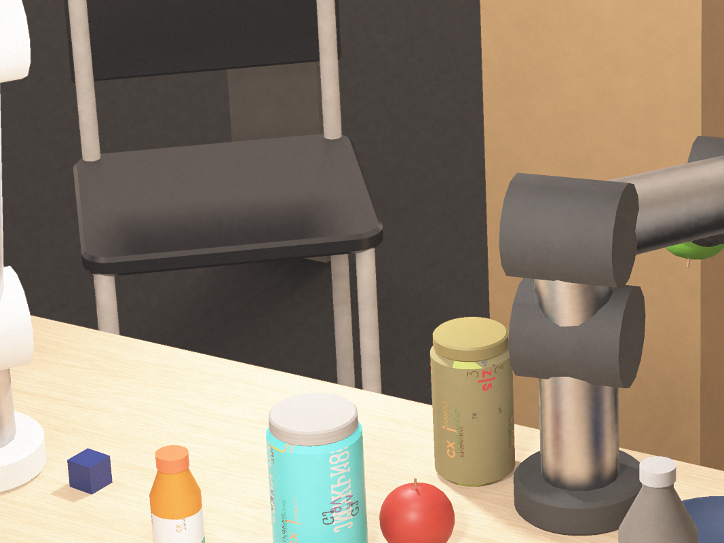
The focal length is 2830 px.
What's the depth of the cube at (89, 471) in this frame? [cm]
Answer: 274
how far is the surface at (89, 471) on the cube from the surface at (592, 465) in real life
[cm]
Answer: 49
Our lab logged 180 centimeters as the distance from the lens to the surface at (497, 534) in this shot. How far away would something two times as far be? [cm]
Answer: 360
